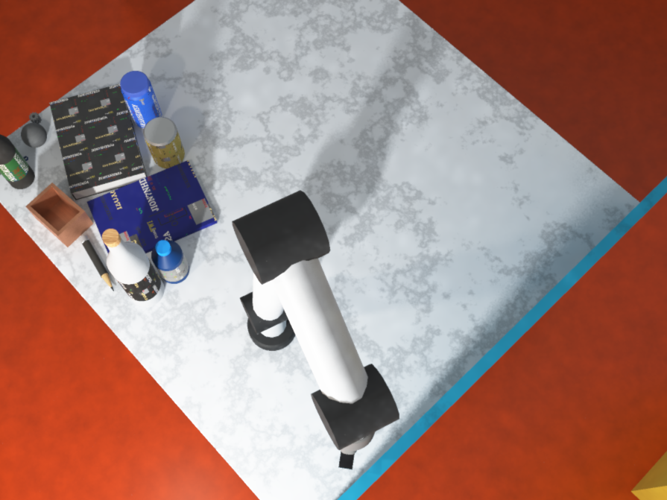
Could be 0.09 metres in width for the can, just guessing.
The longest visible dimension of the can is 0.11 metres.
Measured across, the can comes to 0.07 metres.
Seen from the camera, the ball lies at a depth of 1.66 metres.
